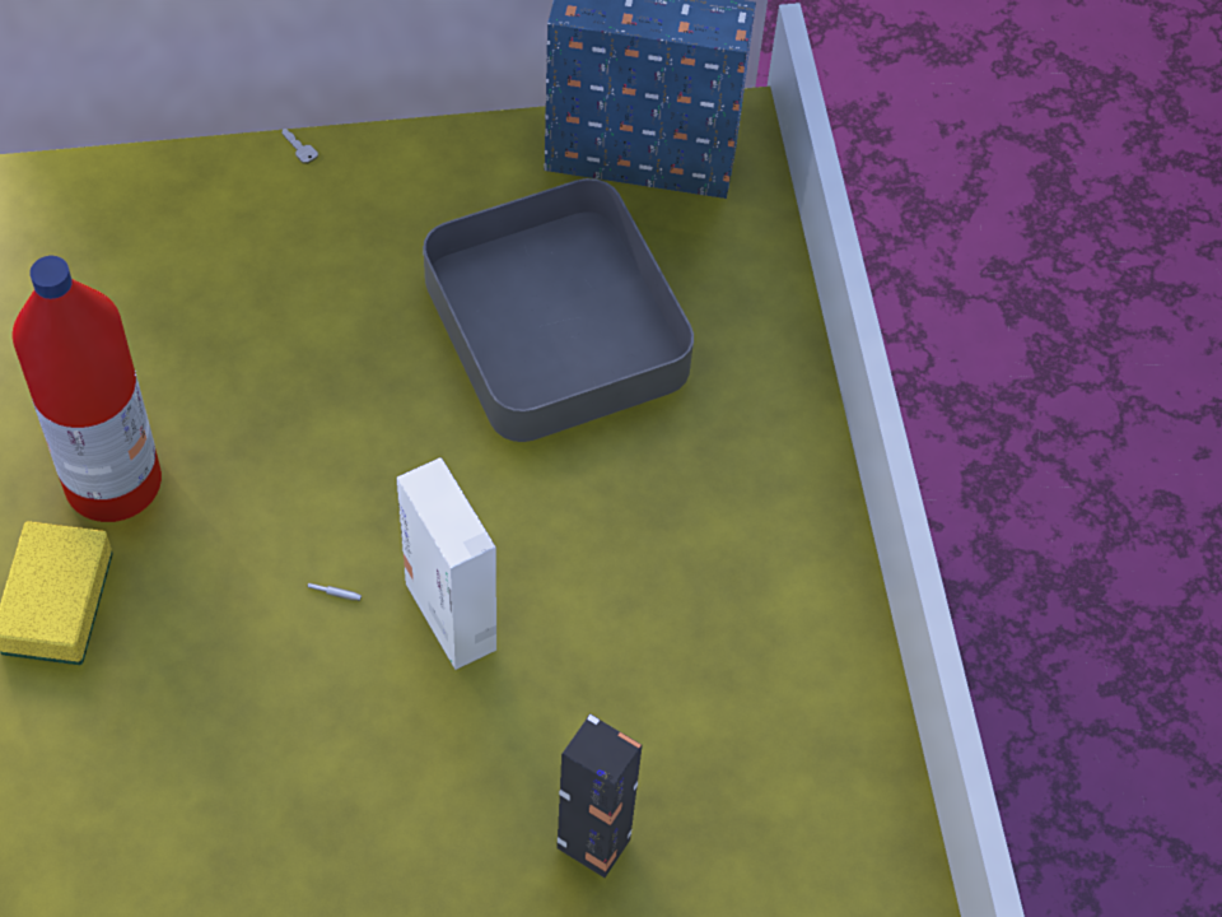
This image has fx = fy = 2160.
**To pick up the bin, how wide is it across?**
0.21 meters.

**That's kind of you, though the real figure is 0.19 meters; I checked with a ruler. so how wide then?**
0.19 meters.

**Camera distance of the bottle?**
1.55 meters.

